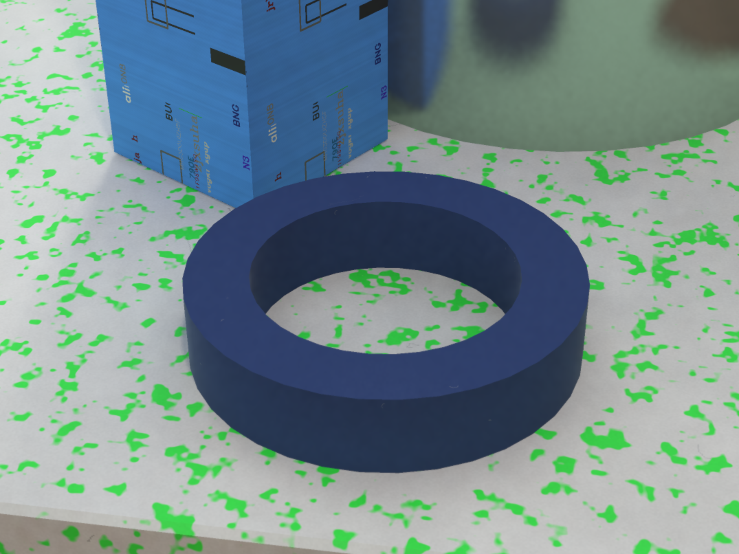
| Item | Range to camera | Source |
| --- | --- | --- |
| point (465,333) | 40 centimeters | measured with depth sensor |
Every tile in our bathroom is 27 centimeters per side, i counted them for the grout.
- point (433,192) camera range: 41.9 centimeters
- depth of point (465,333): 40 centimeters
